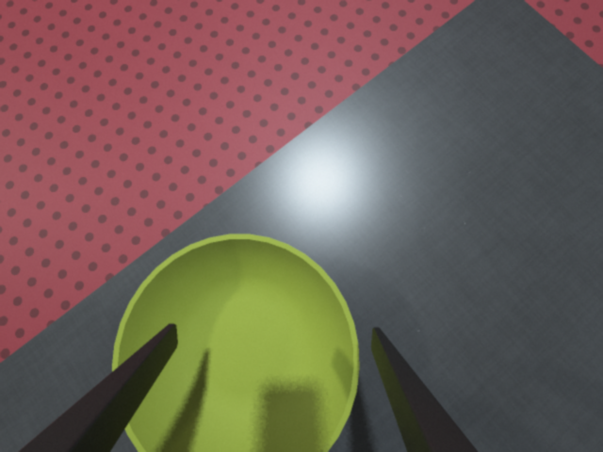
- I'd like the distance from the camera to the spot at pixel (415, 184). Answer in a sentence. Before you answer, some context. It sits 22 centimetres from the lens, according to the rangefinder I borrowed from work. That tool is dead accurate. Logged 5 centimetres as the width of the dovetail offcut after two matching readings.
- The z-distance from the camera to the spot at pixel (415, 184) is 22 centimetres.
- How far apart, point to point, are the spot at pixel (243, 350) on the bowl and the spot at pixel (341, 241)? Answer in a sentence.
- The spot at pixel (243, 350) on the bowl and the spot at pixel (341, 241) are 10.5 centimetres apart.
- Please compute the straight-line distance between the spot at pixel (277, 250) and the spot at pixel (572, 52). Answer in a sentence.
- The segment joining the spot at pixel (277, 250) and the spot at pixel (572, 52) has a length of 29.7 centimetres.
